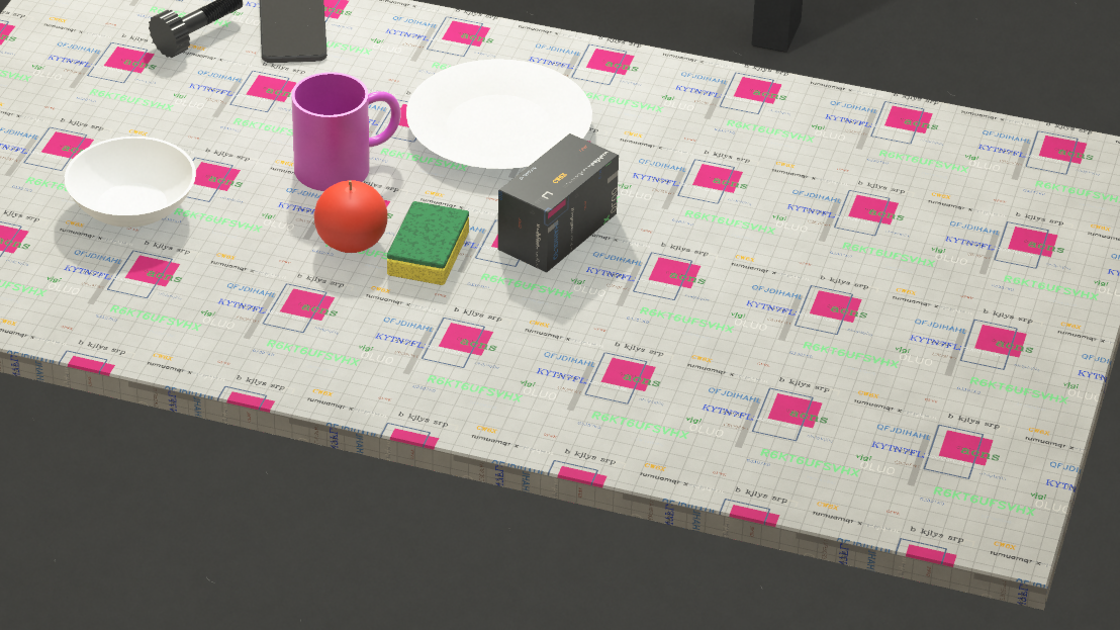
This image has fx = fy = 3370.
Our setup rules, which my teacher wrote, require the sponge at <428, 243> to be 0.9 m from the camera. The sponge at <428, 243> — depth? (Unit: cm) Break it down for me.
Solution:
Physical size: about 6.5 cm
Endpoints: (395, 237), (460, 249)
Size in the image = sqrt((460 - 395)^2 + (249 - 237)^2) = 66 px
Depth = focal length * physical size / size in the image = 3370 * 6.5 / 66 = 331.9 cm
